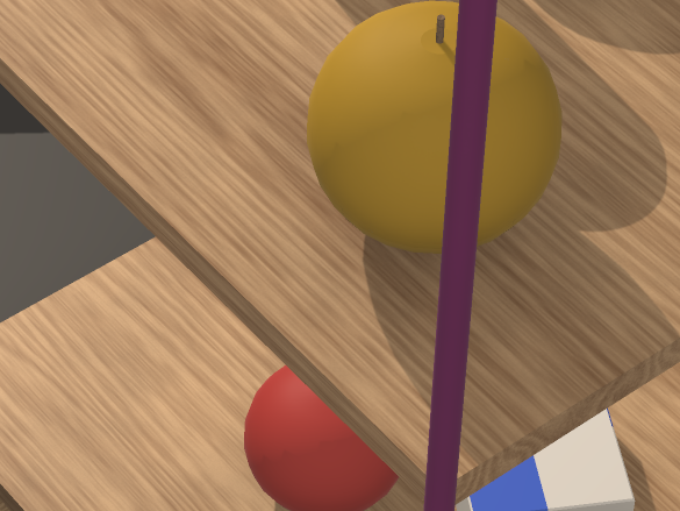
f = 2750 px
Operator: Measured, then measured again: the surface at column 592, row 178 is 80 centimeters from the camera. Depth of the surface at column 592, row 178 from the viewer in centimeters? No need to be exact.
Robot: 80 centimeters.
